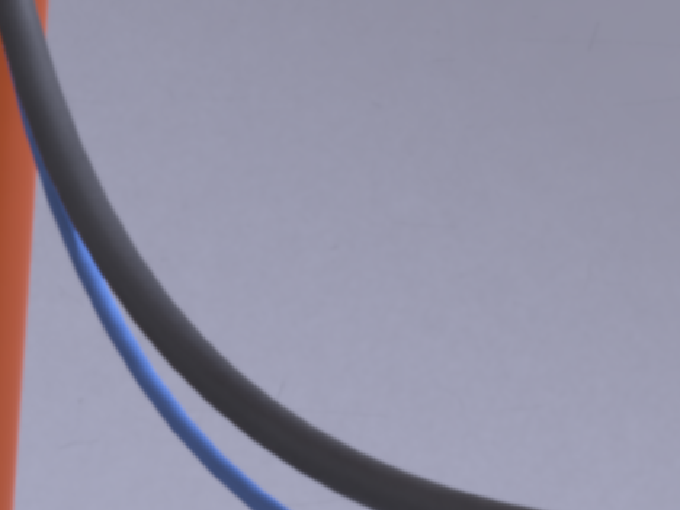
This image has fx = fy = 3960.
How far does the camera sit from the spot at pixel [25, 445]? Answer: ~92.9cm
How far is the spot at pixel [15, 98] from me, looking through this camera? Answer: ~60.3cm
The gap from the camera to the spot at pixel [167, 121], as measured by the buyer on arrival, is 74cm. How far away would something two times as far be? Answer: 148cm
